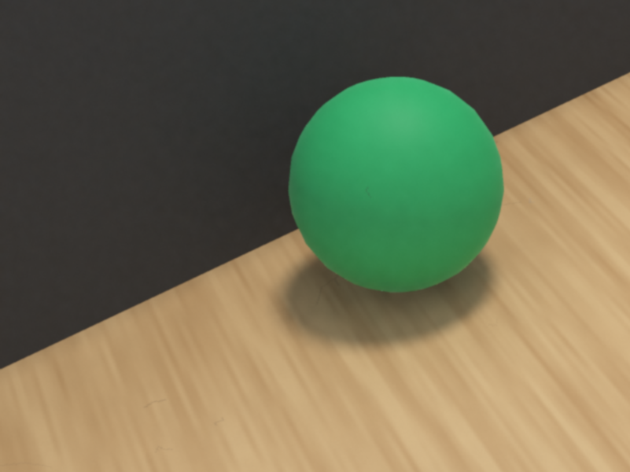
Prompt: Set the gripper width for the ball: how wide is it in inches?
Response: 1.5 inches.

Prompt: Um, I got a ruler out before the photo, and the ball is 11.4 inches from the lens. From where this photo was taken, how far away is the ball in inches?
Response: 11.4 inches.

